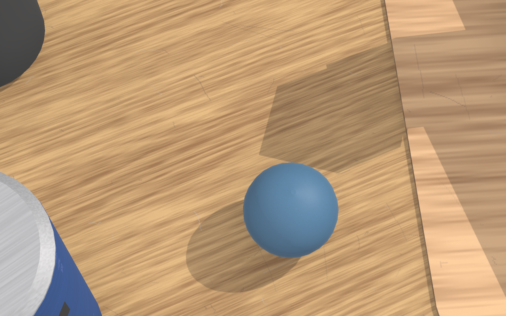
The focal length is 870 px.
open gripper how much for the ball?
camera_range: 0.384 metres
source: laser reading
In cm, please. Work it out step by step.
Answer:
Distance from the camera = 38.4 cm (from the question)
Opposite edges: (257, 243), (324, 176)
Size in pixels = √((324 − 257)² + (243 − 176)²) = 95 px
Actual size = distance from the camera × size in pixels / focal length = 38.4 × 95 / 870 = 4.2 cm
